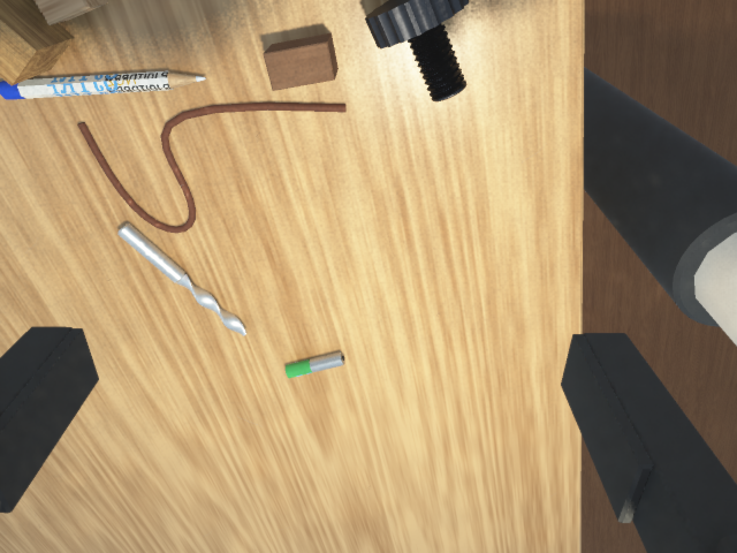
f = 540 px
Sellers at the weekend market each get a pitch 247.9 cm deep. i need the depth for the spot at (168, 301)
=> Around 38.3 cm.
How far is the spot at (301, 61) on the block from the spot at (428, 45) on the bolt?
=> About 6.3 cm.
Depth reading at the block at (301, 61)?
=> About 26.9 cm from the camera.
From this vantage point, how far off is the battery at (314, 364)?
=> Its depth is about 40 cm.
